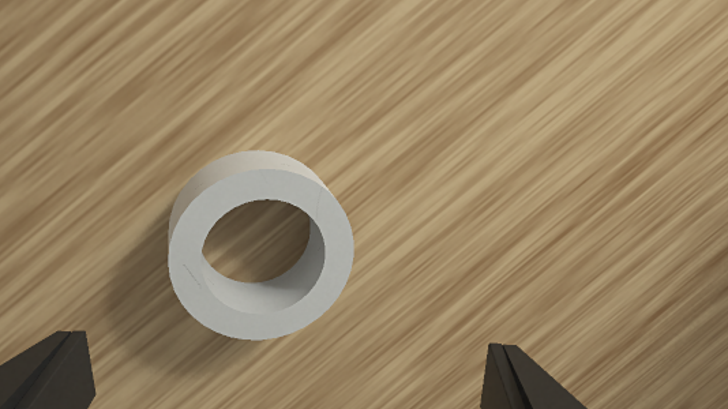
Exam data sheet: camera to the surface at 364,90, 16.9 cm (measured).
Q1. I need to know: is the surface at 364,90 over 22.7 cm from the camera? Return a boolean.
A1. False

